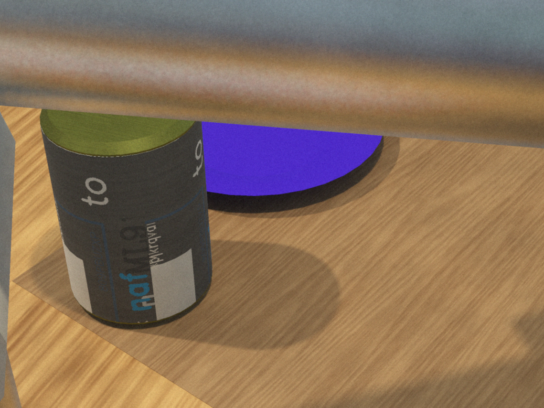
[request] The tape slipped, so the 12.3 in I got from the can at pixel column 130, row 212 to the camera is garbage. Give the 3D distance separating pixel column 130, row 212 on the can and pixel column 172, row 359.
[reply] 3.1 in
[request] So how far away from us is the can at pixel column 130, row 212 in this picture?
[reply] 17.6 in
